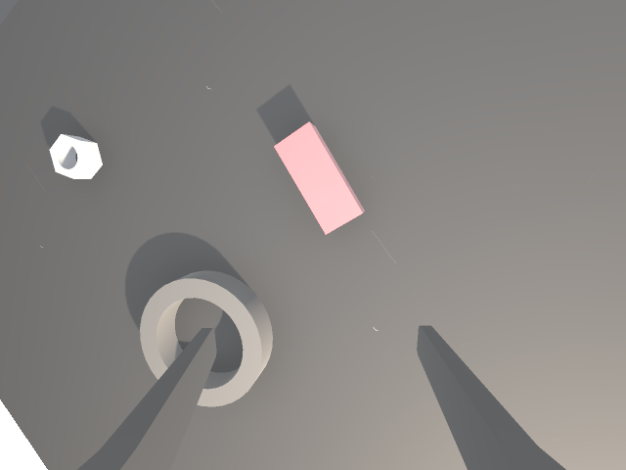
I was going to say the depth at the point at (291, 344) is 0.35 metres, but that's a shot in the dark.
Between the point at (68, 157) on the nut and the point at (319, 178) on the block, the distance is 0.224 metres.
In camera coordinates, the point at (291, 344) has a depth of 0.271 metres.
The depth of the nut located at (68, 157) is 0.286 metres.
